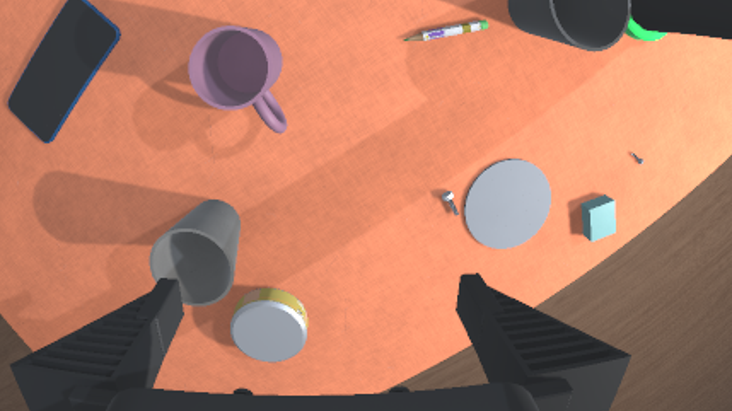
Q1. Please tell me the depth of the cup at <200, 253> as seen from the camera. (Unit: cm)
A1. 44.7 cm.

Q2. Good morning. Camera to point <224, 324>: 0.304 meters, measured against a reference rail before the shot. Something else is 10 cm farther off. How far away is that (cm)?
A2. 40.4 cm.

